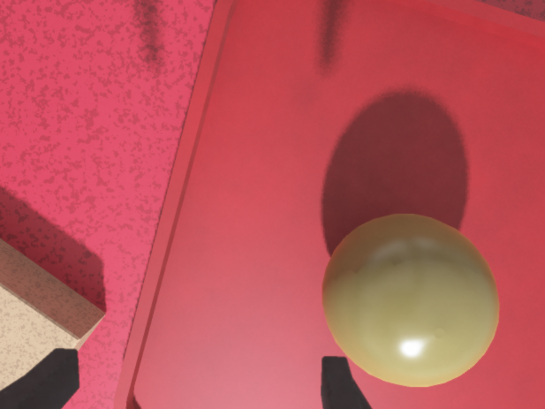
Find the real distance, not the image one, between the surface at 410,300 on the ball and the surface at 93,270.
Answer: I'd say 0.15 m.
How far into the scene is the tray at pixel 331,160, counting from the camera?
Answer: That's 0.19 m.
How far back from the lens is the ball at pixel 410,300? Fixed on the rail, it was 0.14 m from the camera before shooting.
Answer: From what you told me, 0.14 m.
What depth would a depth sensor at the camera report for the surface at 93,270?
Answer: It's 0.21 m away.
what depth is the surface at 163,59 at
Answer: 0.2 m.
